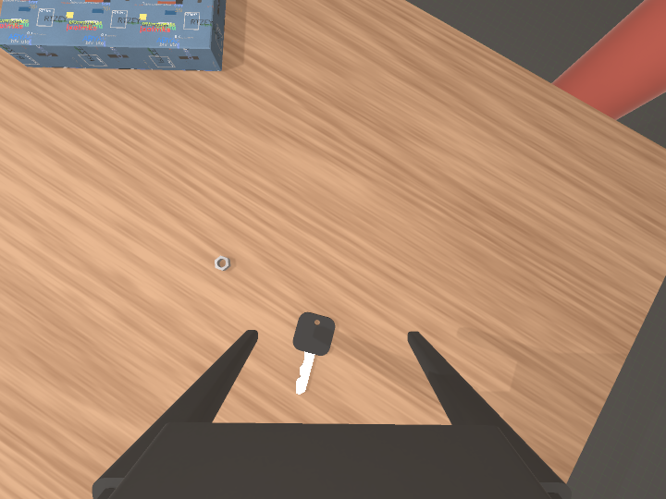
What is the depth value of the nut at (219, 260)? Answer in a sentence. The camera is separated from the nut at (219, 260) by 0.206 m.
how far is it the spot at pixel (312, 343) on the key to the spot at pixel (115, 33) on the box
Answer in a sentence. The distance from the spot at pixel (312, 343) on the key to the spot at pixel (115, 33) on the box is 0.266 m.
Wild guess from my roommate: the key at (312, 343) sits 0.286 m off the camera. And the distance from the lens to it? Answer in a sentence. The camera is separated from the key at (312, 343) by 0.2 m.
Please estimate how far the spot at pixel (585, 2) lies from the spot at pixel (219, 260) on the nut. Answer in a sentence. Taking depth into account, the spot at pixel (219, 260) on the nut and the spot at pixel (585, 2) are 1.612 m apart.
